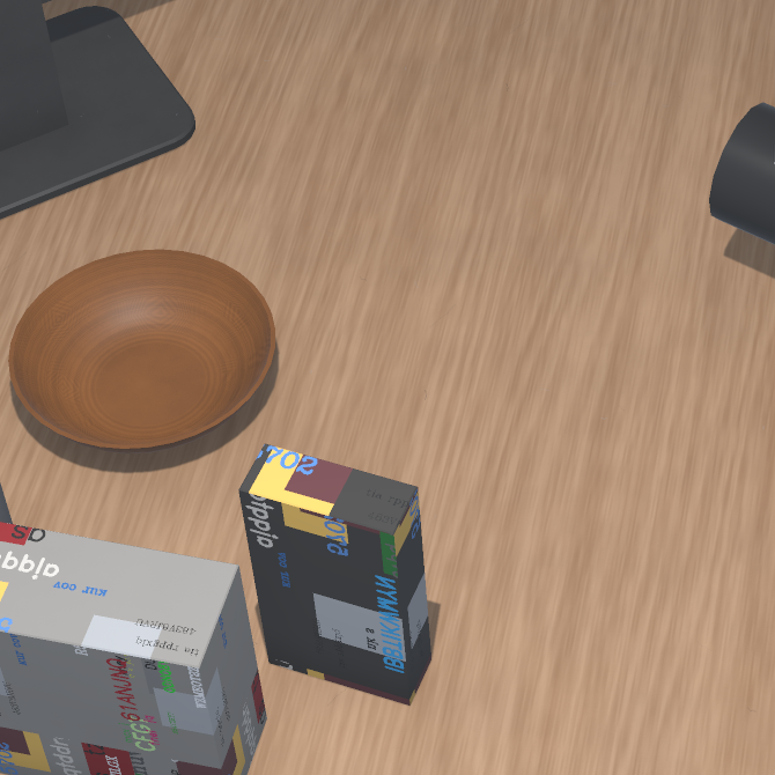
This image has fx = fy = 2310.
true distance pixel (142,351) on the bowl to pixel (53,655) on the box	1 foot.
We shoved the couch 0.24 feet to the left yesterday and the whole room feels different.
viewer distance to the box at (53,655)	4 feet.
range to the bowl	5 feet.
